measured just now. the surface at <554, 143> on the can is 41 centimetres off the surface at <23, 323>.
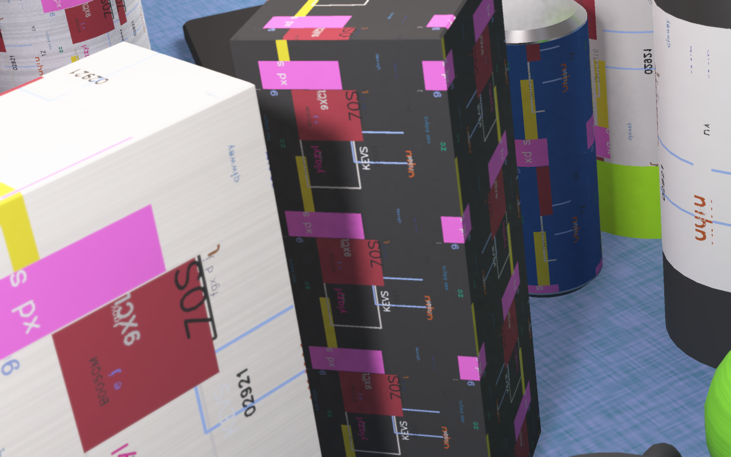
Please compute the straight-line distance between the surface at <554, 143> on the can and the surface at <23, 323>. 41 centimetres
